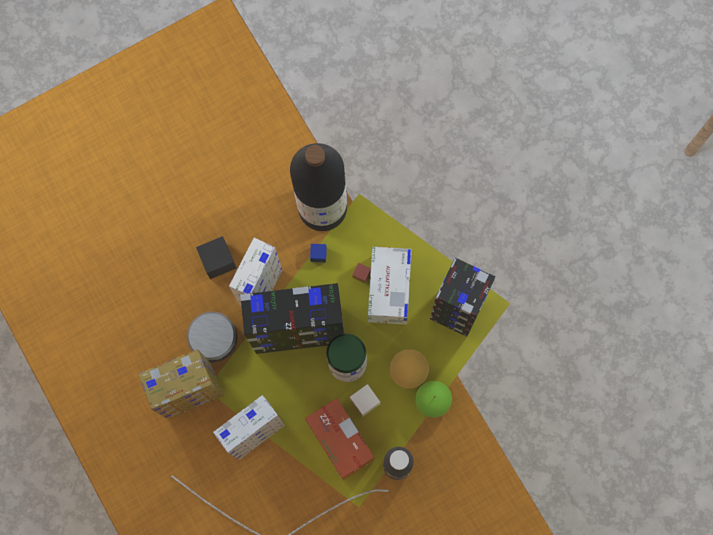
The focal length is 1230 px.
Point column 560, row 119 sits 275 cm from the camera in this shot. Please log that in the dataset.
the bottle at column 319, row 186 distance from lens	176 cm
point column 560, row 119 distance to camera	275 cm
